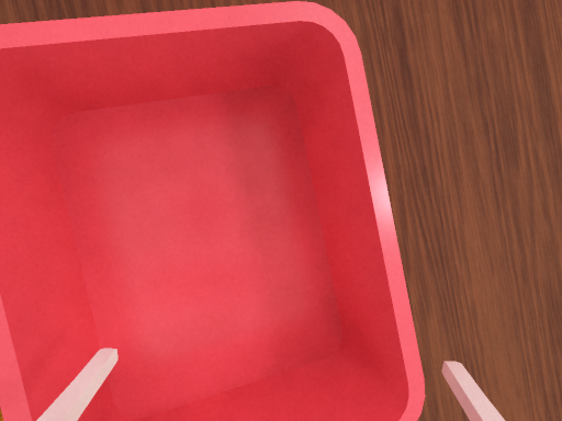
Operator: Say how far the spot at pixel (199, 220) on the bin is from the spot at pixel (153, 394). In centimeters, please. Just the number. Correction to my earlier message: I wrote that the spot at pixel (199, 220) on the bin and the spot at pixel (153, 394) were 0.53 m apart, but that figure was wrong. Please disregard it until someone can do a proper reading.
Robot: 10
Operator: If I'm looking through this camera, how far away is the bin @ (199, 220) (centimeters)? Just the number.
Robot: 19.2
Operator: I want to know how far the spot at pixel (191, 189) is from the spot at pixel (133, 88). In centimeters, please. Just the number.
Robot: 5.9
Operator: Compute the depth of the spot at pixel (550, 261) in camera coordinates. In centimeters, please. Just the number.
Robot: 25.2
